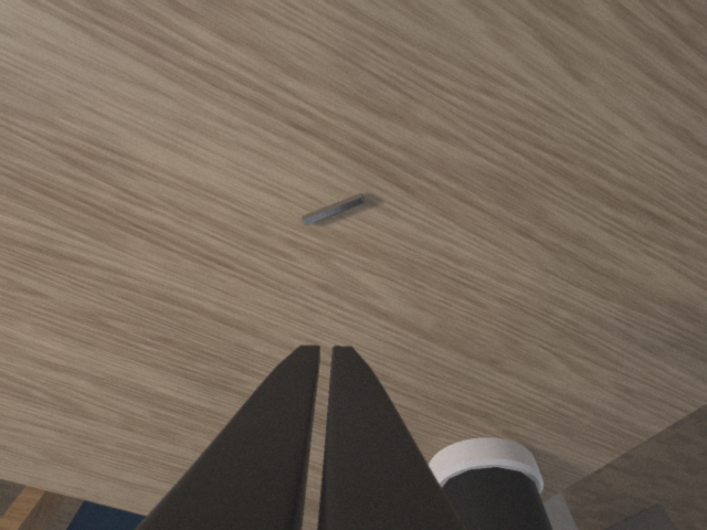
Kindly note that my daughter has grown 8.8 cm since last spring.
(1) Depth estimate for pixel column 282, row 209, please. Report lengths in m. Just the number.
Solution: 0.187
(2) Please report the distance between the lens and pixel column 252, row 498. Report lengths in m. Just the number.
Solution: 0.071
